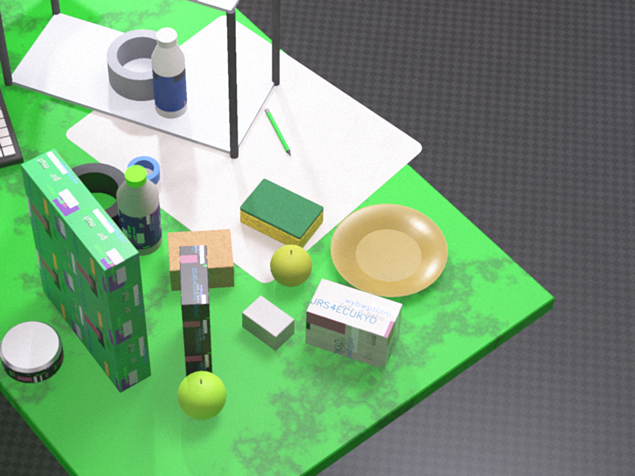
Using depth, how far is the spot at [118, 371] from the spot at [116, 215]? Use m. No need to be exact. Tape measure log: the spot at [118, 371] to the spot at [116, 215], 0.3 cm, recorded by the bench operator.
0.3 cm can't be right. It looks like about 0.3 m.
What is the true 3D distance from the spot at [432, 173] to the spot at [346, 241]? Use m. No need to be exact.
0.9 m
